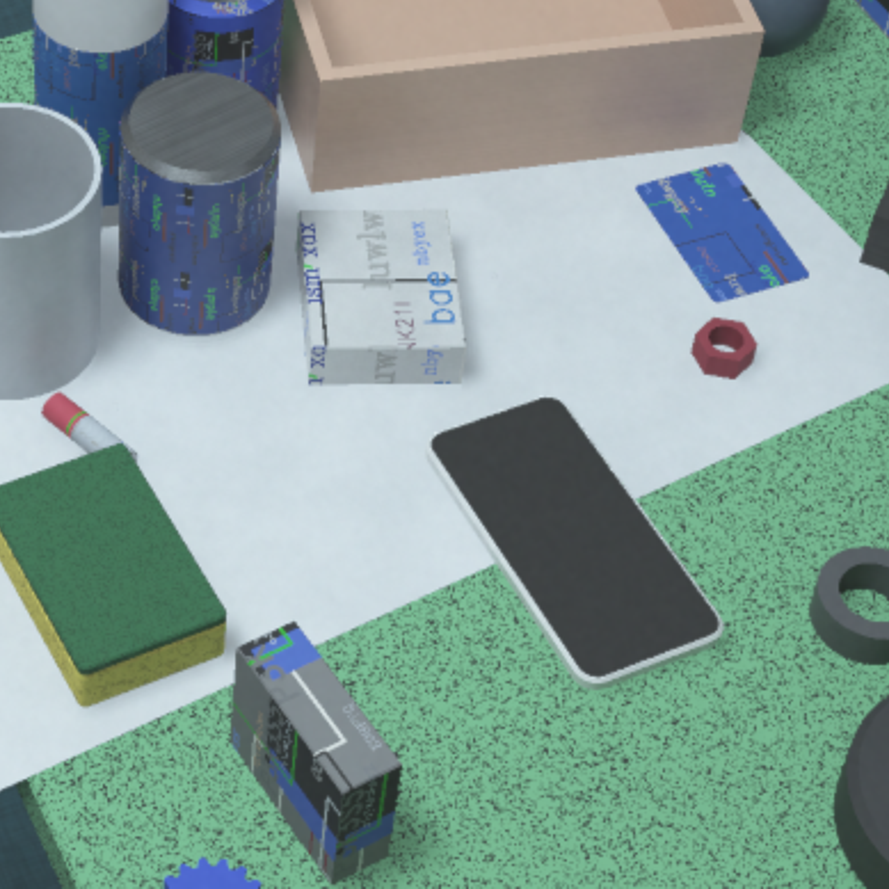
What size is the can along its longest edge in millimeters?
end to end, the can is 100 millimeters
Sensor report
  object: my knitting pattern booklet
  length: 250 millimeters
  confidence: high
100 millimeters
